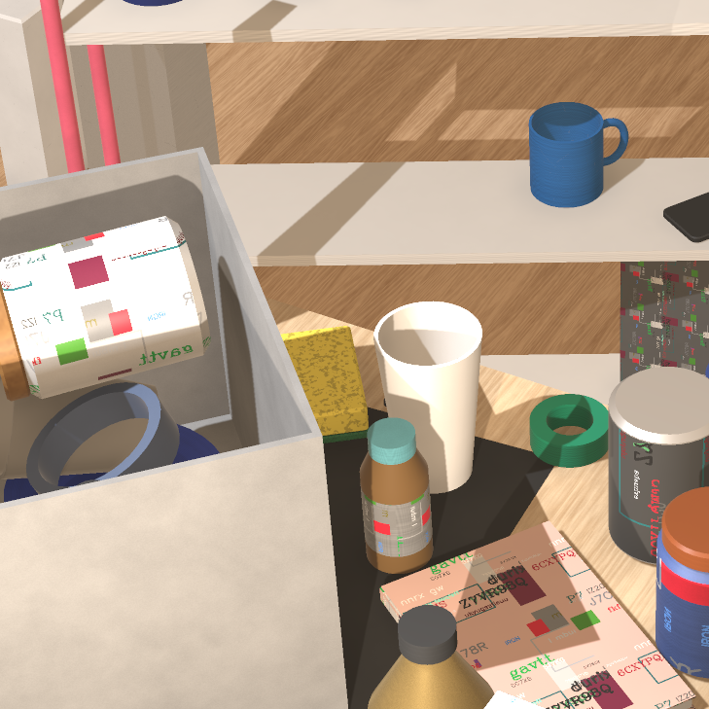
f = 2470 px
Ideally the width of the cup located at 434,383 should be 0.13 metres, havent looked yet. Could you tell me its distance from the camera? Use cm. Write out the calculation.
True size ≈ 5.9 cm
Edge pixels: (385, 397), (477, 397)
Size in pixels = 477 - 385 = 92 px
Distance from the camera = focal length · true size / size in pixels = 2470 · 5.9 / 92 = 158.4 cm
